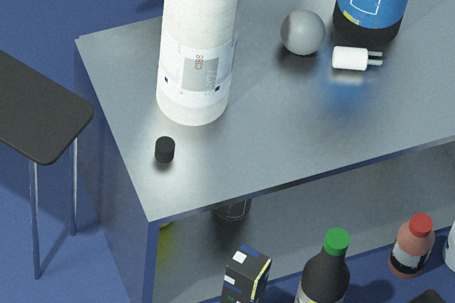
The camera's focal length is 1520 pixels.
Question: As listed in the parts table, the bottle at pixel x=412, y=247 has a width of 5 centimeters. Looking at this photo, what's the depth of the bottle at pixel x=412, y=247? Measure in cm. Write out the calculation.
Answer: Actual size = 5.0 cm (as stated)
Edges: (395, 239), (429, 252)
Size in the image = √((429 - 395)² + (252 - 239)²) = 36 px
Distance from the camera = focal length × actual size / size in the image = 1520 × 5.0 / 36 = 211.1 cm
